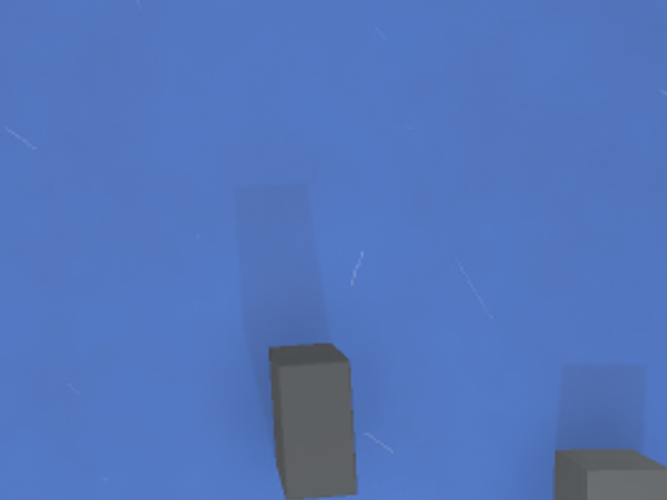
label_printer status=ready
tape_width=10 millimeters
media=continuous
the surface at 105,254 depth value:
459 millimeters.
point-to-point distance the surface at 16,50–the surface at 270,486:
258 millimeters.
